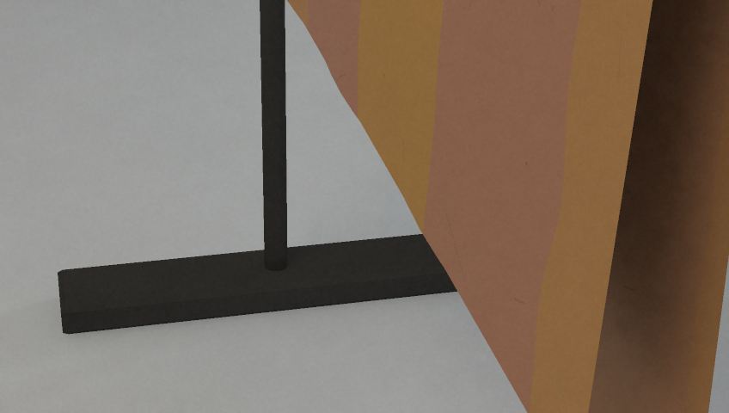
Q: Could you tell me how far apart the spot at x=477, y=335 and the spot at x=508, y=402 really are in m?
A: They're about 0.041 meters apart.
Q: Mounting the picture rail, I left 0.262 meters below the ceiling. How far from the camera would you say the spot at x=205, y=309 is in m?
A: Maybe 0.497 meters.
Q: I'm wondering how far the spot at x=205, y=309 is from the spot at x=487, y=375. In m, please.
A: Approximately 0.106 meters.
